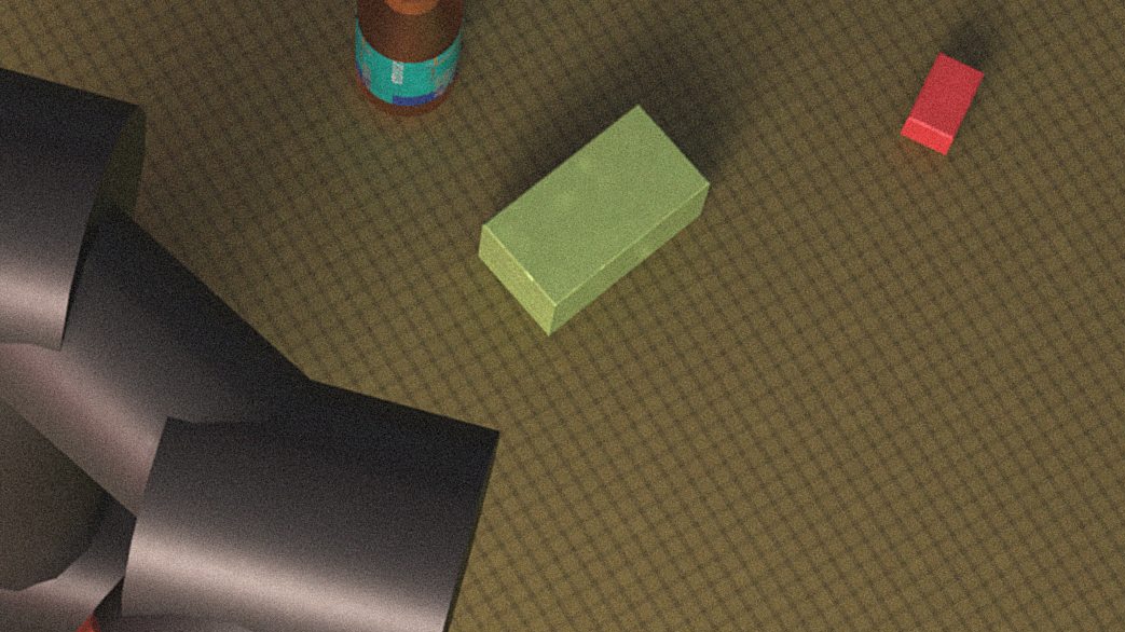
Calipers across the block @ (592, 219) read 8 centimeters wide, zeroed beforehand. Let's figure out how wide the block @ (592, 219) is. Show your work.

Physical size = 8.0 cm, as given
So the width is 8.0 cm.
